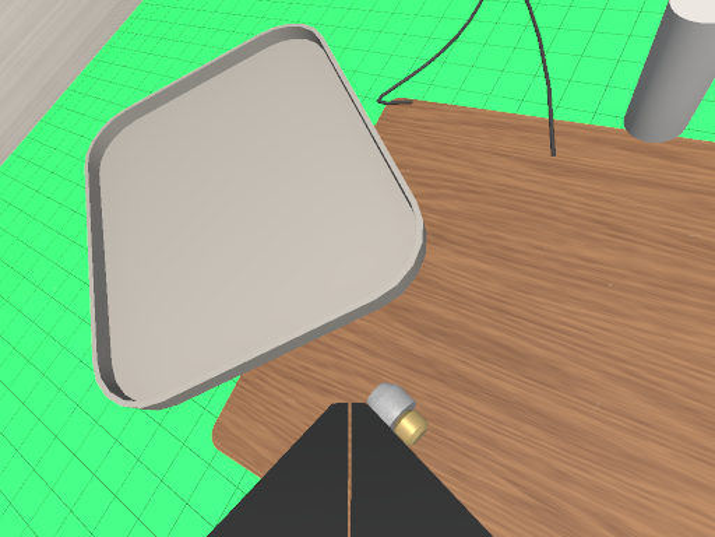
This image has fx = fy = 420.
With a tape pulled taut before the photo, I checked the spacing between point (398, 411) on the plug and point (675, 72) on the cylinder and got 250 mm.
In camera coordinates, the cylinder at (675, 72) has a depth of 238 mm.
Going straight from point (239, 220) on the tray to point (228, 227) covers 12 mm.
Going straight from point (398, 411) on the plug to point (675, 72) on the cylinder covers 250 mm.
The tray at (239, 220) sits 362 mm from the camera.
